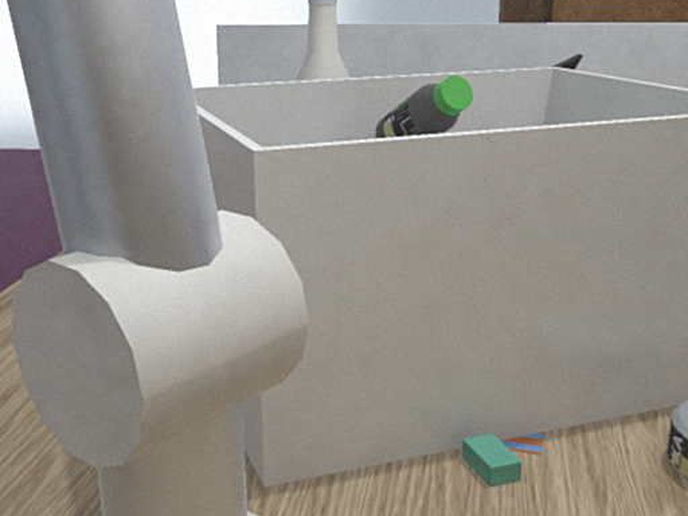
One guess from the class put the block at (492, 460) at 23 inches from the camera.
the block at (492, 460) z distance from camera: 22.3 inches.
